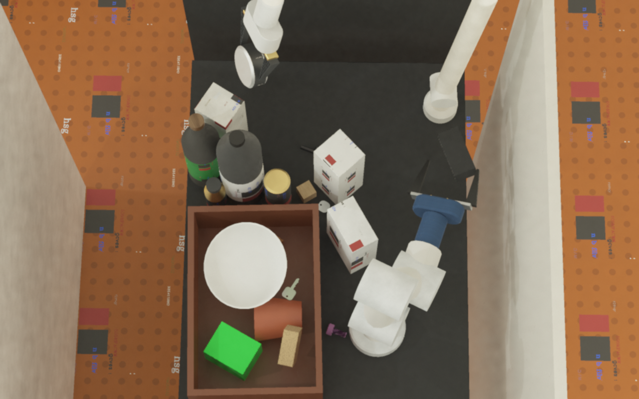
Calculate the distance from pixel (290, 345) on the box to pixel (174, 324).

About 3.7 feet.

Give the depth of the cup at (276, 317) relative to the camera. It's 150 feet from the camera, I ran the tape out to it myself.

That 150 feet doesn't fit this picture. I'd estimate 10.2 feet.

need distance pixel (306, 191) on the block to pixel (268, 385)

About 1.3 feet.

